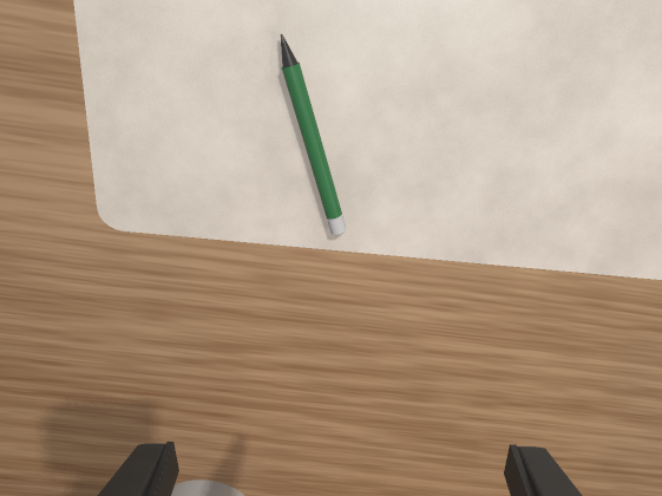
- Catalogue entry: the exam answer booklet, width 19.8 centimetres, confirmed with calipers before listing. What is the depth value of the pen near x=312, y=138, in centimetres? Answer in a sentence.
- Measured from the camera, the pen near x=312, y=138 is 32.4 centimetres away.
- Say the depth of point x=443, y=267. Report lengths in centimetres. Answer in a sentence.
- Relative to the camera, point x=443, y=267 sits at a depth of 38 centimetres.
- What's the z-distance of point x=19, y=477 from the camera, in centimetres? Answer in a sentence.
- Point x=19, y=477 has a depth from the camera of 48.5 centimetres.
